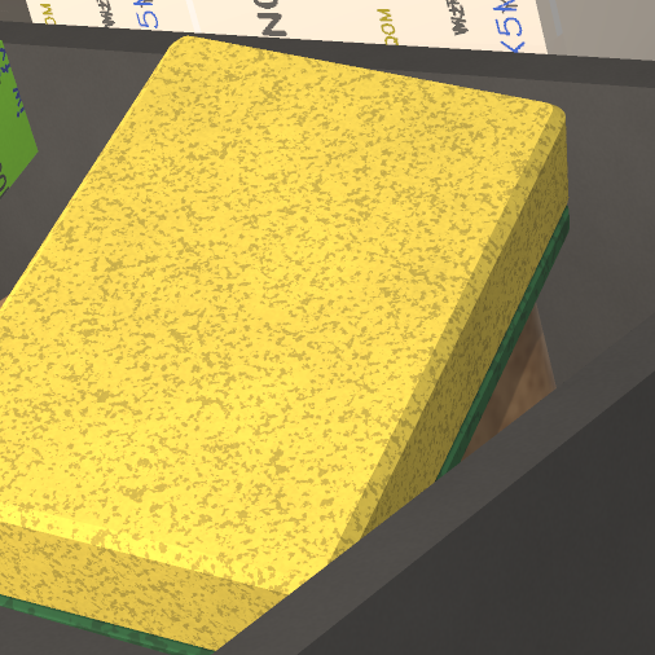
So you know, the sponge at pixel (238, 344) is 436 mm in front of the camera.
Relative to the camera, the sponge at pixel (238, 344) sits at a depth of 436 mm.
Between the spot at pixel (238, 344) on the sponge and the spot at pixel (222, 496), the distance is 31 mm.
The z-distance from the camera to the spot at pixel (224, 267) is 449 mm.
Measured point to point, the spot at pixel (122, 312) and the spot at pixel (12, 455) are 33 mm apart.
